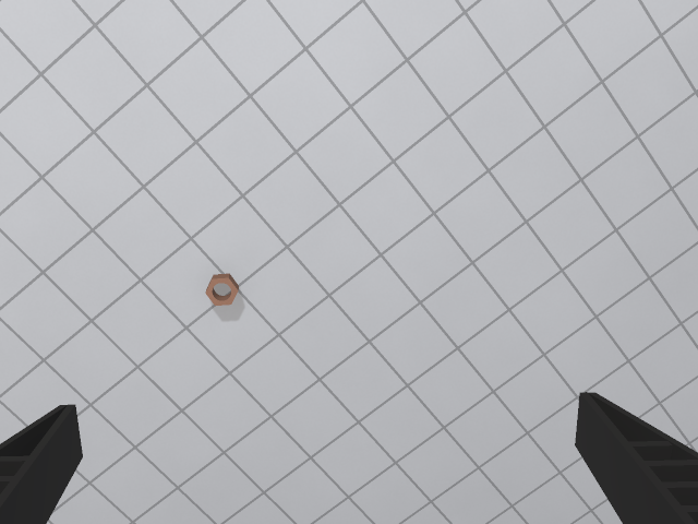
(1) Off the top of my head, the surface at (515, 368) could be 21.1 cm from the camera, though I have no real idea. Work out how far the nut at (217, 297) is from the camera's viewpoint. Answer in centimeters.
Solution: 23.7 cm
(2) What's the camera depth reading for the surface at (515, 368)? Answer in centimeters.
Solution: 25.9 cm
